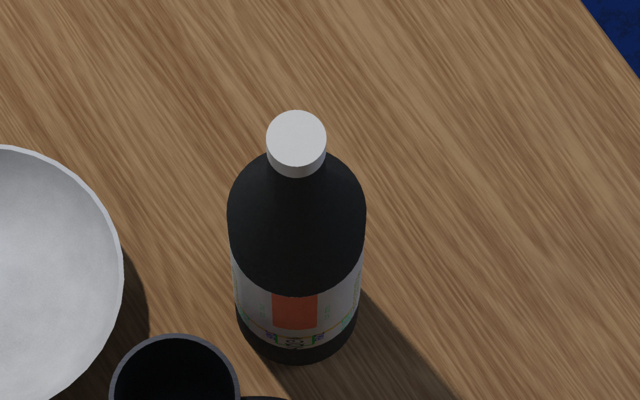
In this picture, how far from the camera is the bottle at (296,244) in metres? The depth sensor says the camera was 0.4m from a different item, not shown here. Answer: 1.2m
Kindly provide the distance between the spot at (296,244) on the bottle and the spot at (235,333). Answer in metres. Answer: 0.2m
